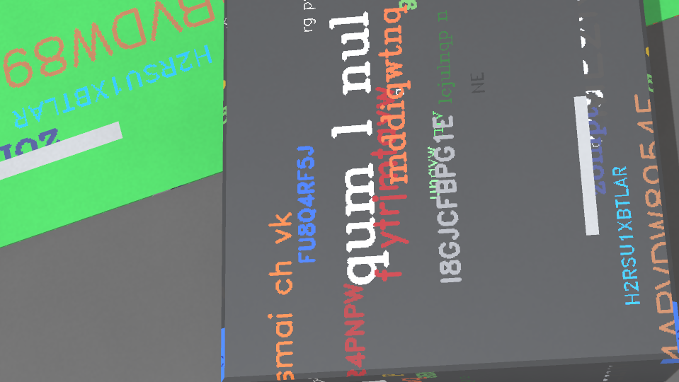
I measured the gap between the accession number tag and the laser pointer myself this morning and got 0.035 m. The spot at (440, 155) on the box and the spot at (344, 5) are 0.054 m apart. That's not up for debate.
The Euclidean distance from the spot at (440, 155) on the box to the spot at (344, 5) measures 0.054 m.
